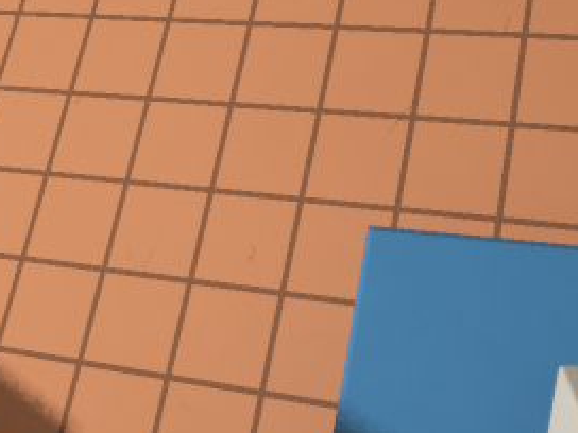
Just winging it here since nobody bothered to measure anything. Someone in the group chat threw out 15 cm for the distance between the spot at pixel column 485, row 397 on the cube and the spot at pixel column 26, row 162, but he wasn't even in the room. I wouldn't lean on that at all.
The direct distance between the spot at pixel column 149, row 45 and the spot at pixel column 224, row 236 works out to 6 cm.
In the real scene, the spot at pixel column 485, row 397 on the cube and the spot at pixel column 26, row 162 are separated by 14 cm, point to point.
